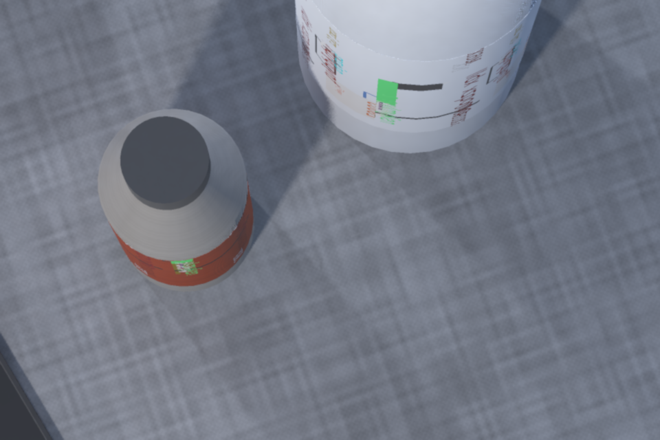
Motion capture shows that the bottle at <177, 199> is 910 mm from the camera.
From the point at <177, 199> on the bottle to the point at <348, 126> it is 154 mm.
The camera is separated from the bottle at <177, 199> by 910 mm.
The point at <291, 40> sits 1071 mm from the camera.
